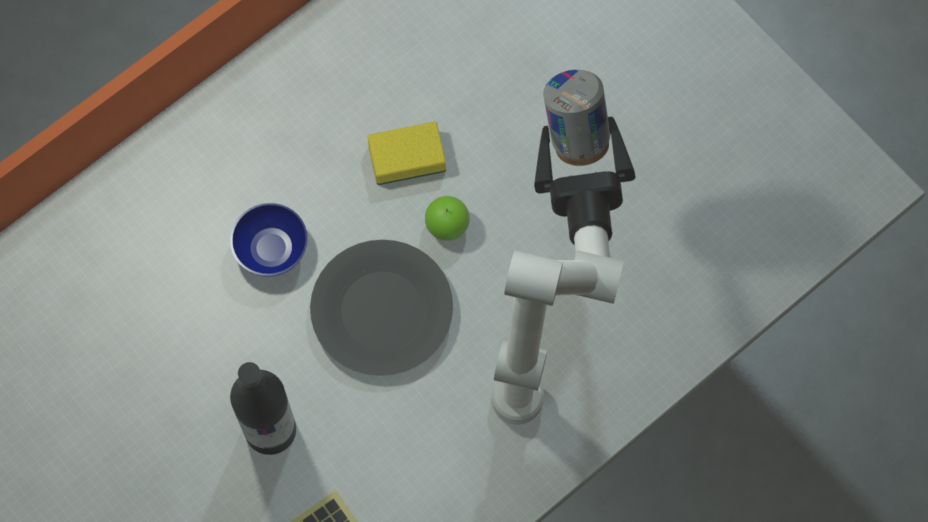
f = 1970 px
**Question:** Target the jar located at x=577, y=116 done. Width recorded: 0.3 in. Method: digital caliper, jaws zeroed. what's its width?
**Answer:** 0.3 in can't be right. It looks like about 0.3 ft.

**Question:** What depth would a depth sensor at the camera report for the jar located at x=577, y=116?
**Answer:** roughly 8.8 ft

